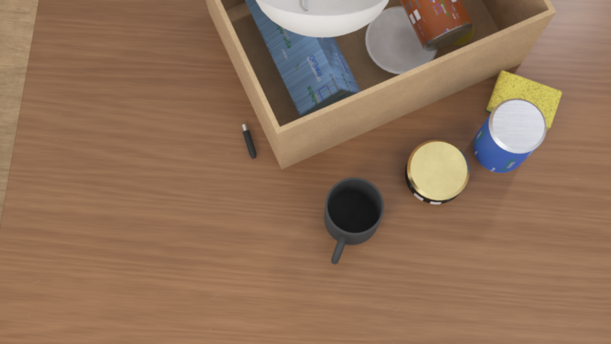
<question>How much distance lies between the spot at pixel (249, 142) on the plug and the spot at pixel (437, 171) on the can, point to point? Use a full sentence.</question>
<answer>The segment joining the spot at pixel (249, 142) on the plug and the spot at pixel (437, 171) on the can has a length of 262 millimeters.</answer>
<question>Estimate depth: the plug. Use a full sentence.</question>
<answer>The distance from the camera to the plug is 1131 millimeters.</answer>
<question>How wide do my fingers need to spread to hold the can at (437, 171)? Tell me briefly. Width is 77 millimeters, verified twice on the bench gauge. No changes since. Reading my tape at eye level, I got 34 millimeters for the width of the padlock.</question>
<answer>Edge to edge, the can at (437, 171) spans 77 millimeters.</answer>
